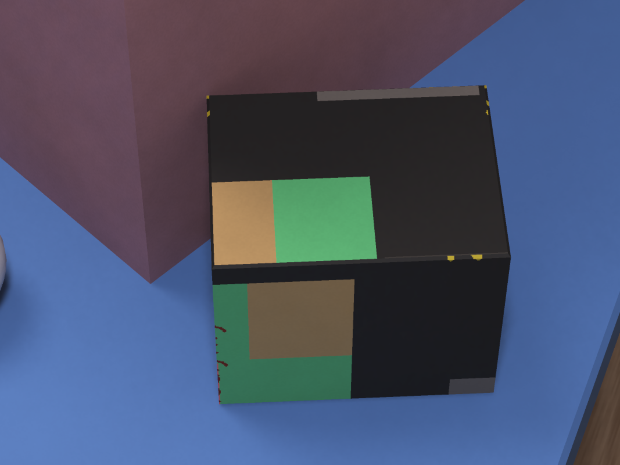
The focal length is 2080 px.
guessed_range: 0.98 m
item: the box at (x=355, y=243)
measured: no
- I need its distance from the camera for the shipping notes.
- ~0.574 m
